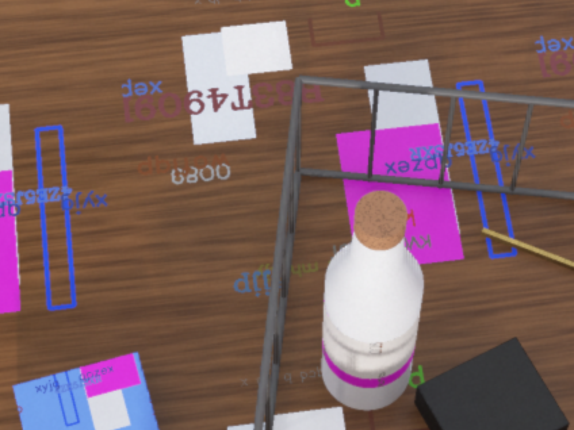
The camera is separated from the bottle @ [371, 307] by 1134mm.
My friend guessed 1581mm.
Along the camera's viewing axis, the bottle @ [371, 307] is 1134mm out.
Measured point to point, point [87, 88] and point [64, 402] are 252mm apart.
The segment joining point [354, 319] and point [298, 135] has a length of 193mm.
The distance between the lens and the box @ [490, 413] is 1234mm.
